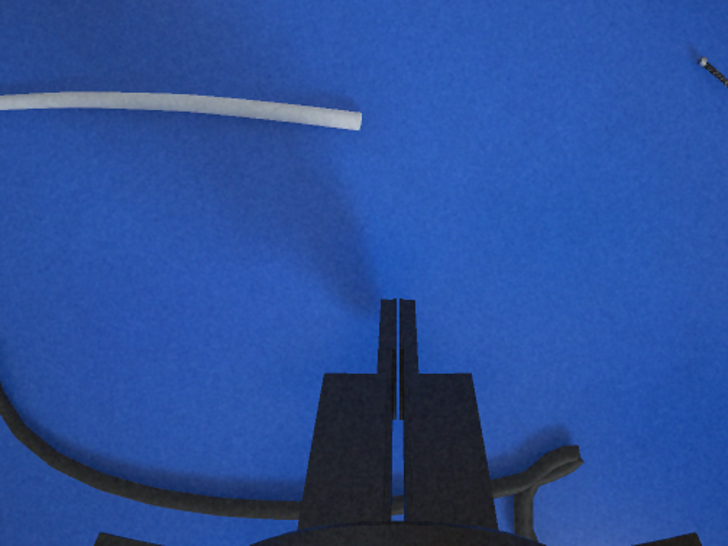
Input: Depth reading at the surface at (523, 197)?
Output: 0.154 metres
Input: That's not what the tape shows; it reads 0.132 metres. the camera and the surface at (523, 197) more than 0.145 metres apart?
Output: Nope
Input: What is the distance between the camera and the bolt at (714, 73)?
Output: 0.126 metres
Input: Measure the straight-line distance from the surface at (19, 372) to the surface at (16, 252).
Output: 0.038 metres
